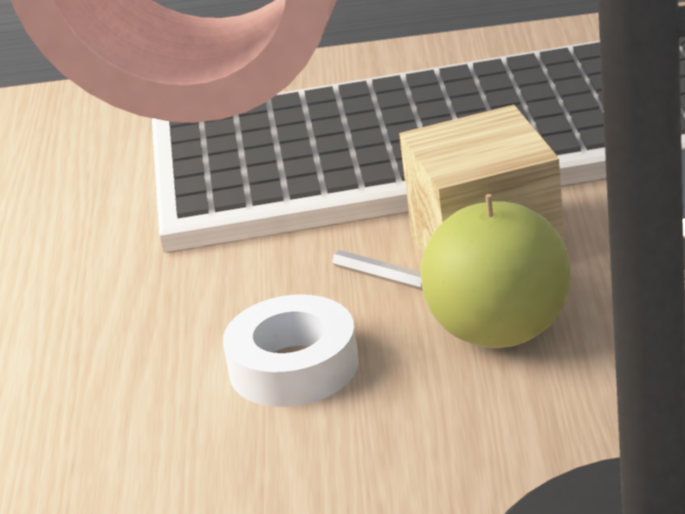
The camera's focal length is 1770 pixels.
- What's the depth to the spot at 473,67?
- 0.983 m
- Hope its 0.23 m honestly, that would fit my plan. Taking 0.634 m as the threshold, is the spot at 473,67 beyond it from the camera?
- yes
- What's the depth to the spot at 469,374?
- 0.77 m
